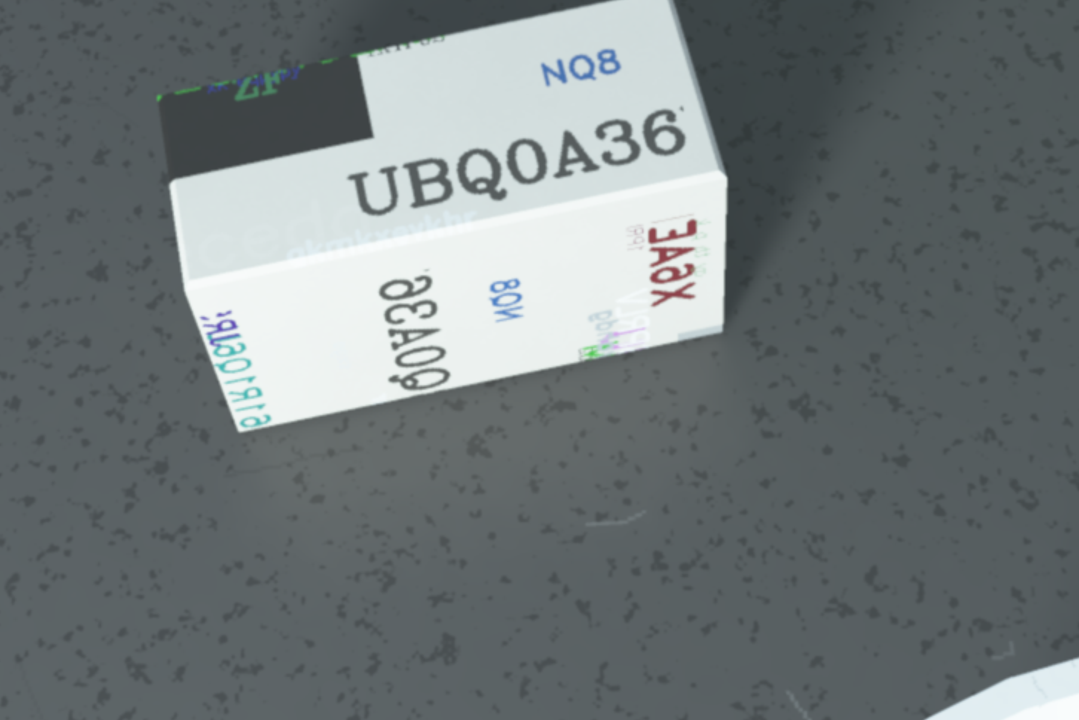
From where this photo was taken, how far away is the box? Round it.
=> 11 inches from the camera.
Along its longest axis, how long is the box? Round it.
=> close to 3 inches
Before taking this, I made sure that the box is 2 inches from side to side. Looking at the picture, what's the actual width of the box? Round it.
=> Based on your figure, 2 inches.
